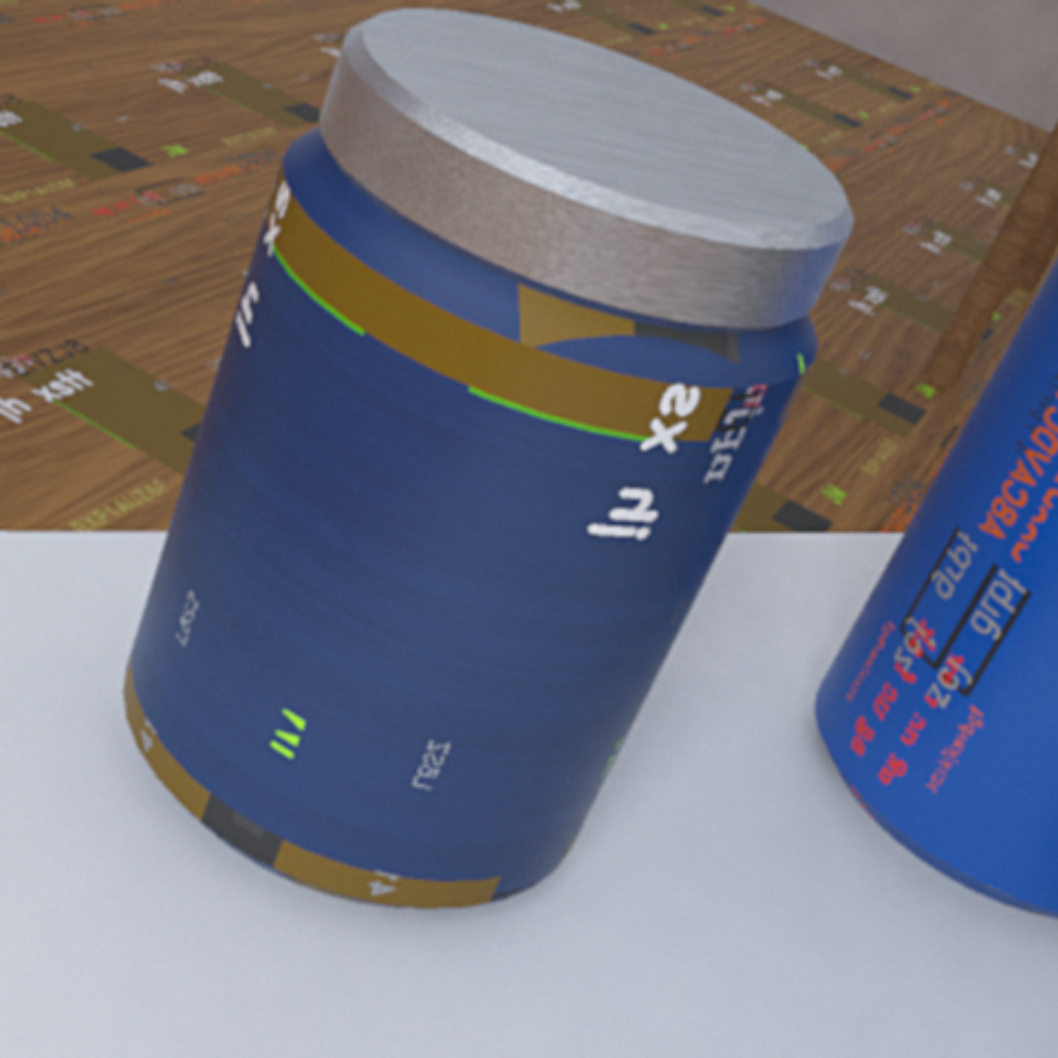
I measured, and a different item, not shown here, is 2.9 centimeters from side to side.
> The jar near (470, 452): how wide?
7.5 centimeters.
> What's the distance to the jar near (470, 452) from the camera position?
22.6 centimeters.
